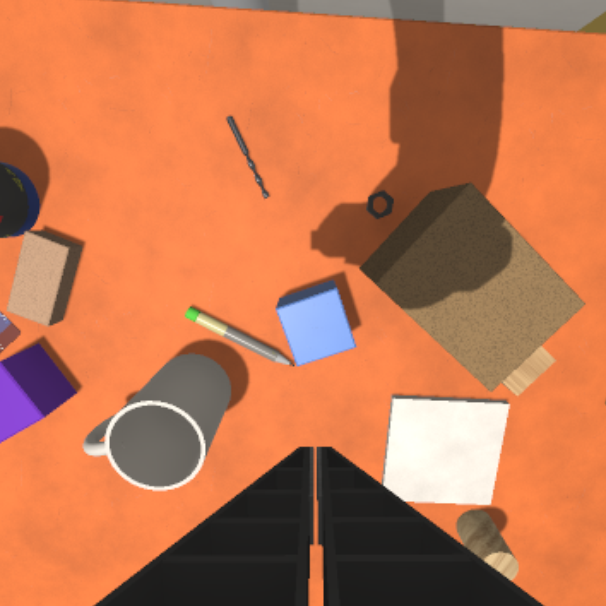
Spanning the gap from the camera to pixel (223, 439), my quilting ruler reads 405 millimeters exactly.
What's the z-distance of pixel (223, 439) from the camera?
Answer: 405 millimeters.
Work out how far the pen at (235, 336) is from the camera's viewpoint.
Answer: About 377 millimeters.
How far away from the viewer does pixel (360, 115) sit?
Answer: About 355 millimeters.
